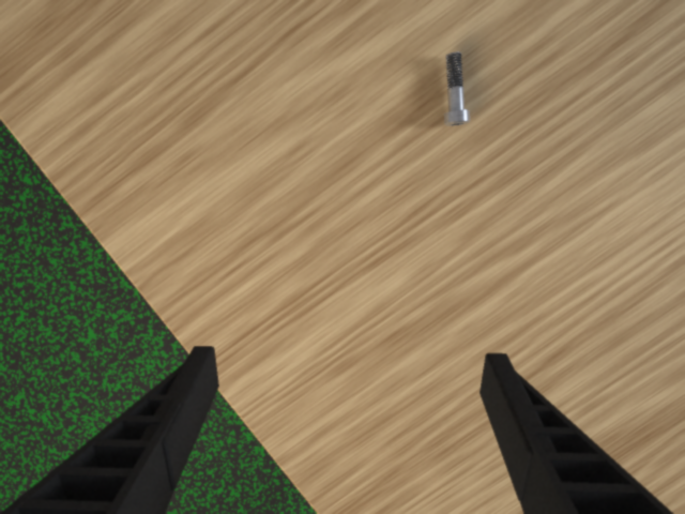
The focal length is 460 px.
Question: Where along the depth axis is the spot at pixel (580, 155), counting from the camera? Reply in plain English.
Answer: 23.5 cm from the camera.

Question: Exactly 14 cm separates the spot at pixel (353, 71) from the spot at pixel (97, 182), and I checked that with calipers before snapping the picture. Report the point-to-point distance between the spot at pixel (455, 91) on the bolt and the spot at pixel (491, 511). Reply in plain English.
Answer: It comes to 22.8 cm.

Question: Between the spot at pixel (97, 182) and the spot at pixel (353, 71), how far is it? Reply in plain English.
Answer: Based on your figure, 14 cm.

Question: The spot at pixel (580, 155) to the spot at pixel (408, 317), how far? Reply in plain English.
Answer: 12.1 cm

